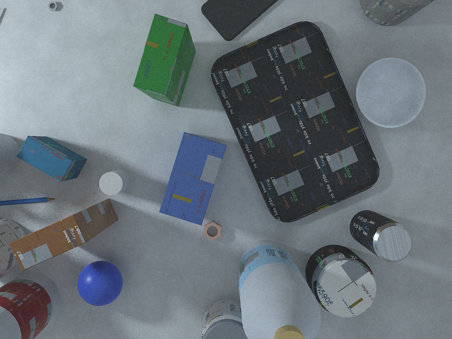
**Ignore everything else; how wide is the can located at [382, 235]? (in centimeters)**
5.1 cm

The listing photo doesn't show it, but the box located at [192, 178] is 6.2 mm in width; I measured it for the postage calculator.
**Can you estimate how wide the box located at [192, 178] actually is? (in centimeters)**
It looks closer to 6.2 cm, so I'd double-check that 6.2 mm.

